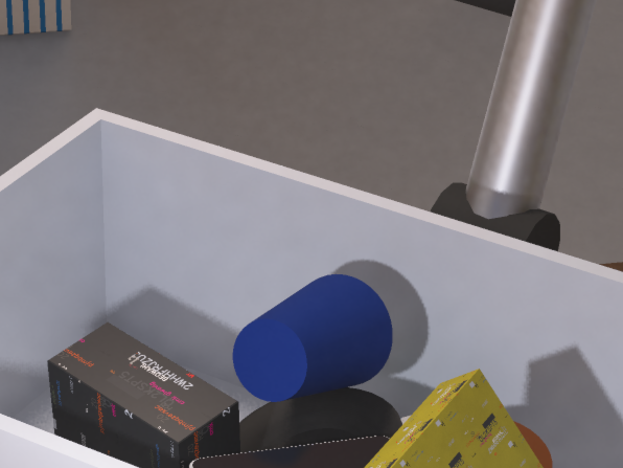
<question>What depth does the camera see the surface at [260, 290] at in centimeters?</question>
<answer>185</answer>
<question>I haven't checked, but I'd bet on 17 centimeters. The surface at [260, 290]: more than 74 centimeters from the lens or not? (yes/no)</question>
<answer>Yes.</answer>
